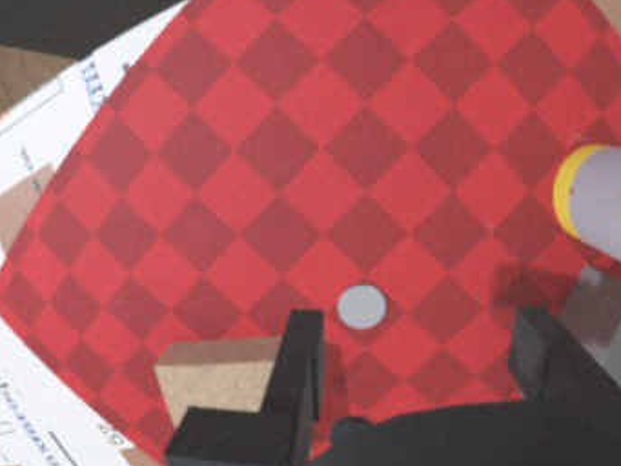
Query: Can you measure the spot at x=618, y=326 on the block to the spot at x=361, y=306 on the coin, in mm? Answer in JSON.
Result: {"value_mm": 113}
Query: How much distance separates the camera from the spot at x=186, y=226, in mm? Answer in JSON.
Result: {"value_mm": 196}
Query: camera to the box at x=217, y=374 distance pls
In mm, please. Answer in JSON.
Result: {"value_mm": 185}
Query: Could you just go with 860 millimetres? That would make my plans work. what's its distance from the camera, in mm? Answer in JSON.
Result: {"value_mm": 185}
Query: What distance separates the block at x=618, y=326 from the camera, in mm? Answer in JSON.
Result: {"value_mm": 149}
